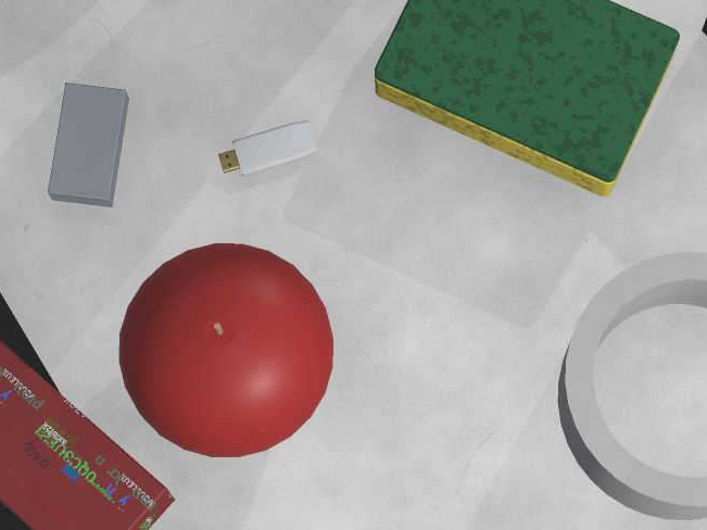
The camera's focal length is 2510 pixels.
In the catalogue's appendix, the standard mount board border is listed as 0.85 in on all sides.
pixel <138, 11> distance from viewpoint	40.5 in
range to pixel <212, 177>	39.9 in
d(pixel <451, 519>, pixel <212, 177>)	6.6 in
